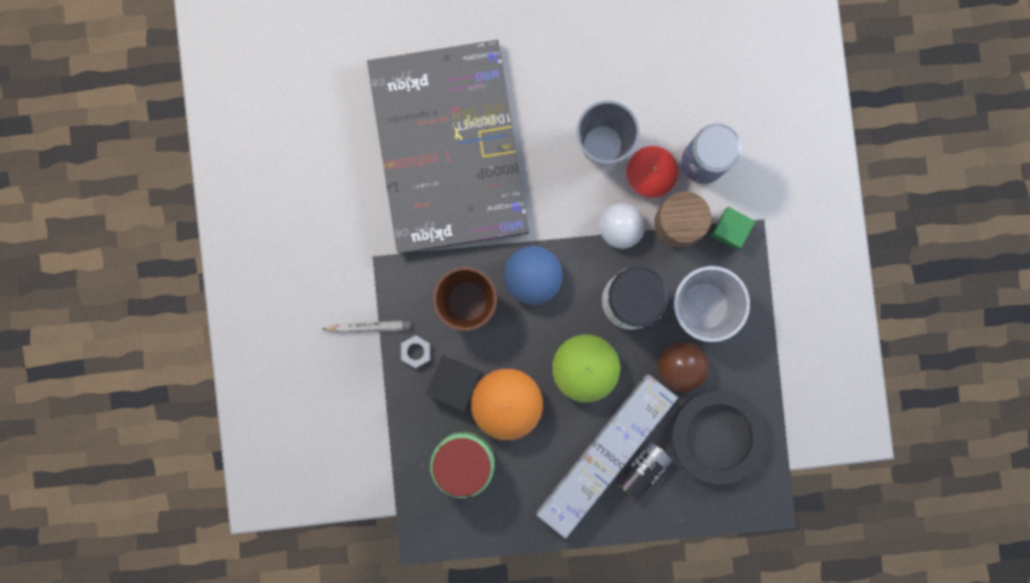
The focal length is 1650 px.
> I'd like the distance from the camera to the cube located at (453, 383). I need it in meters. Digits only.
1.86
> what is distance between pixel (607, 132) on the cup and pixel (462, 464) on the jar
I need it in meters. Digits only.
0.42
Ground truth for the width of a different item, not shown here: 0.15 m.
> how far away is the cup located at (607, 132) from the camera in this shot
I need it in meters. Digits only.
1.92
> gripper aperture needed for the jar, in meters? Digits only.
0.07
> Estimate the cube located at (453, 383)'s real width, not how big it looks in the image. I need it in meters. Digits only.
0.05
